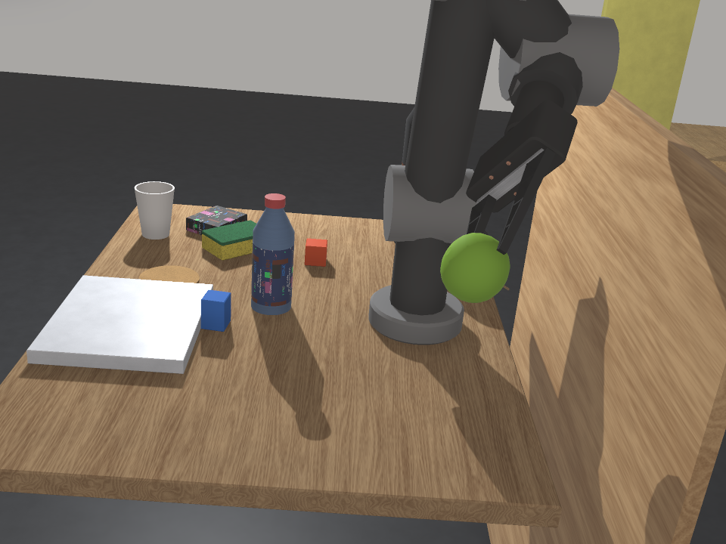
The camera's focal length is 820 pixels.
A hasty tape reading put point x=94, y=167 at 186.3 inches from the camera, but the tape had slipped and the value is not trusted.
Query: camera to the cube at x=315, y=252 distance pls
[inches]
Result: 55 inches.
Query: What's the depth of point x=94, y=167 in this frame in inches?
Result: 157.4 inches.
